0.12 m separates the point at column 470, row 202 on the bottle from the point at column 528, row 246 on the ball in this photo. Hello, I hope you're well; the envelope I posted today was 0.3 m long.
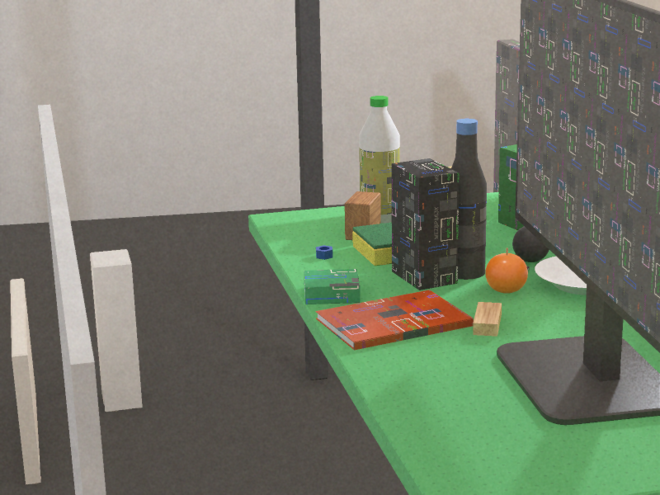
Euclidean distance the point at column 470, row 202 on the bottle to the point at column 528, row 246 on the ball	0.12 m.
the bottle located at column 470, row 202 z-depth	1.65 m.
